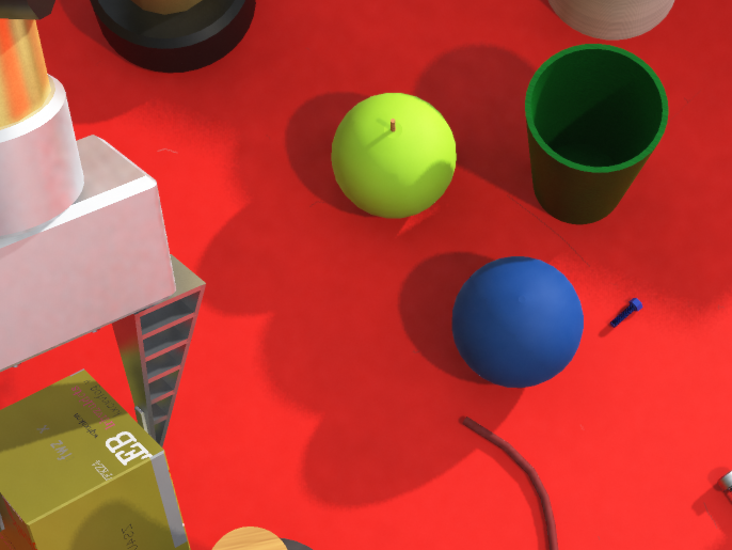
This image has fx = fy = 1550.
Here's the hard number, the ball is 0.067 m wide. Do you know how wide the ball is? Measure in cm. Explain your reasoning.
Actual size ≈ 6.7 cm (from the question)
Answer: 6.7 cm
